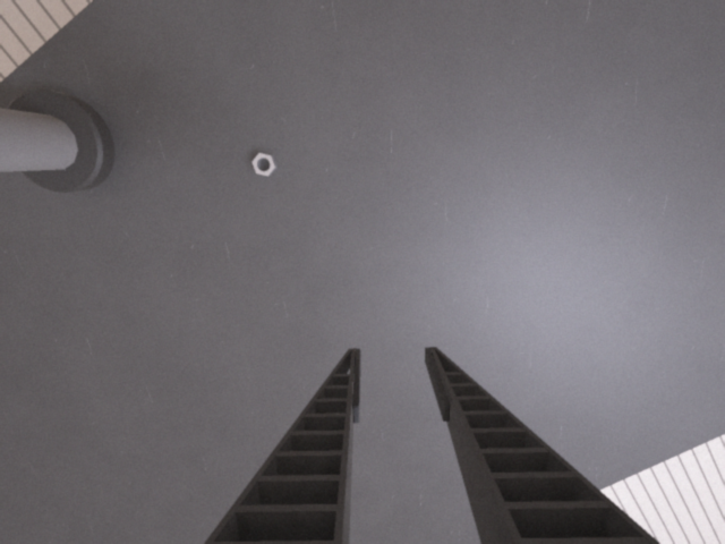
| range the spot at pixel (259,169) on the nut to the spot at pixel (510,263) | 10.8 inches |
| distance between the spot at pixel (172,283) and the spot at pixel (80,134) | 6.3 inches |
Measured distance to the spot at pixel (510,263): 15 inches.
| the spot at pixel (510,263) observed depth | 15 inches |
